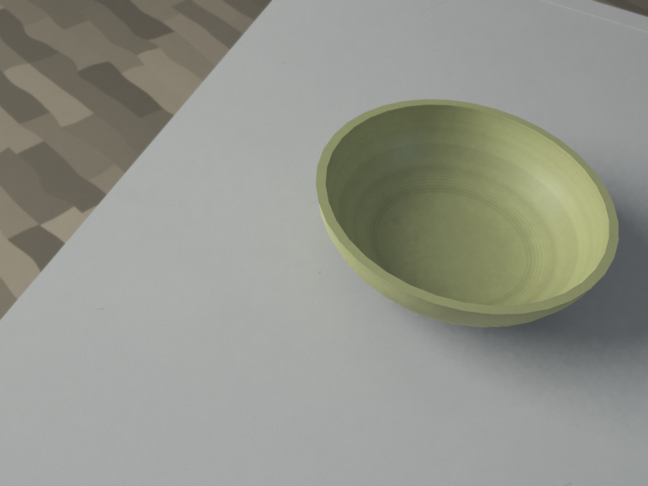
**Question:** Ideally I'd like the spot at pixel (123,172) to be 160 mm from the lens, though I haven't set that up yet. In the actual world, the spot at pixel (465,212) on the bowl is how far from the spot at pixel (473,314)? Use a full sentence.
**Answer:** Going straight from the spot at pixel (465,212) on the bowl to the spot at pixel (473,314) covers 67 mm.

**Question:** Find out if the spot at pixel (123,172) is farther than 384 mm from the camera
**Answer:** yes

